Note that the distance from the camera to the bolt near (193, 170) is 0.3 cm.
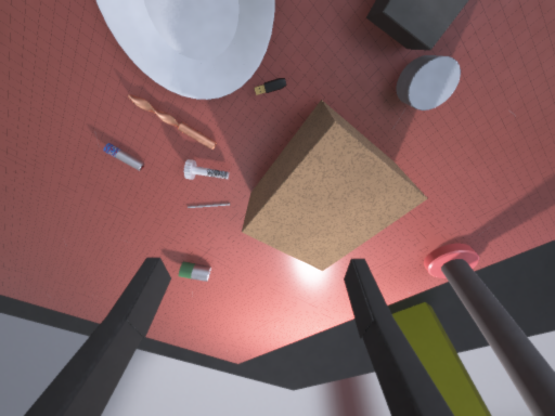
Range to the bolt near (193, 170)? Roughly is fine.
Roughly 0.3 metres. The 0.3 cm figure must have the wrong number or unit.
